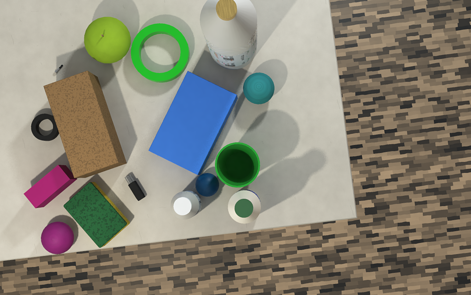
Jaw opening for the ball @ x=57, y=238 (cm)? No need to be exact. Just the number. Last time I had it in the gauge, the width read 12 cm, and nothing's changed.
12

